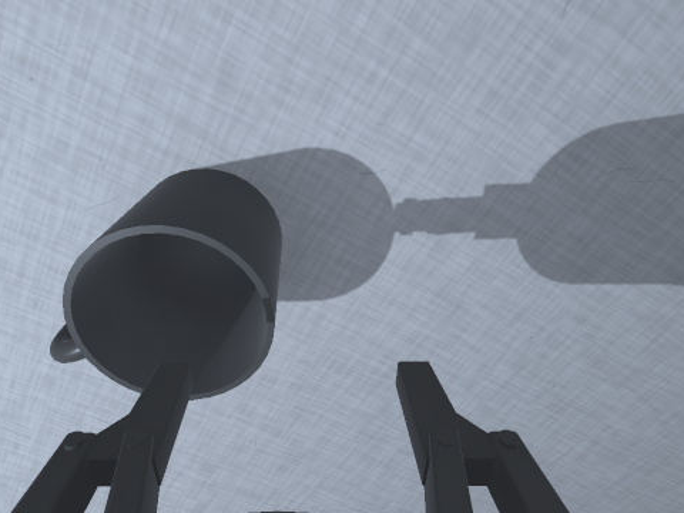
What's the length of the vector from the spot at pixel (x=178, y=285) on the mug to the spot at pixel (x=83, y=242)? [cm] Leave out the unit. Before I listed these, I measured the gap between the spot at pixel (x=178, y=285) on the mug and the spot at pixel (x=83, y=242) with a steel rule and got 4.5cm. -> 4.5
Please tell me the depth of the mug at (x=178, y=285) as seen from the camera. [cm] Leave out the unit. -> 18.2
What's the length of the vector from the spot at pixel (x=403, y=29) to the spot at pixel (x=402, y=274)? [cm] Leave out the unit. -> 9.9
